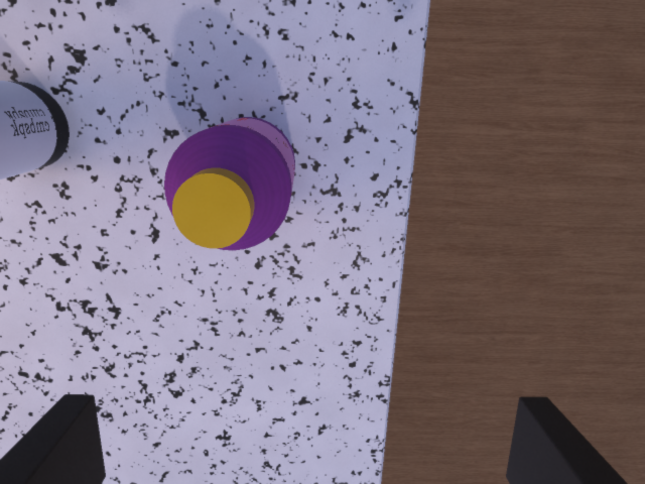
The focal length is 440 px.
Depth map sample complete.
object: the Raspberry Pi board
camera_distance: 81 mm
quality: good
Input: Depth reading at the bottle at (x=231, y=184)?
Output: Approx. 166 mm.
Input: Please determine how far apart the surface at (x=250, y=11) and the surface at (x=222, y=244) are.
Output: Approx. 160 mm.
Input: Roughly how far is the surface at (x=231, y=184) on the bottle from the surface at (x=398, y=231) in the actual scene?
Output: Approx. 164 mm.
